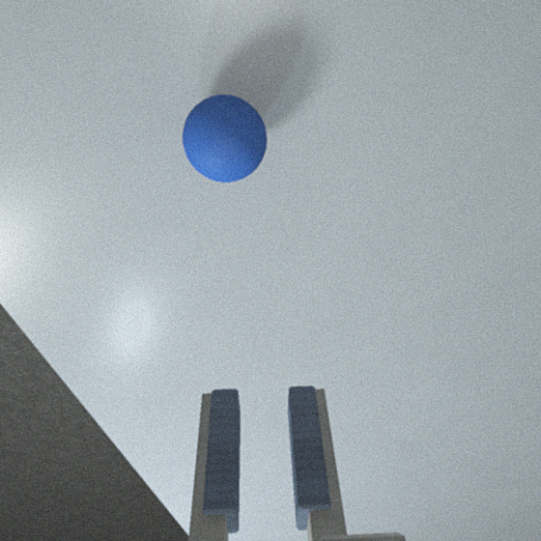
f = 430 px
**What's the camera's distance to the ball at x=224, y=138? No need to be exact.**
around 0.16 m

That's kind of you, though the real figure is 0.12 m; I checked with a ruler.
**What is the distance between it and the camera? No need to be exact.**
0.12 m

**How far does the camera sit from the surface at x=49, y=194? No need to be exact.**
around 0.16 m

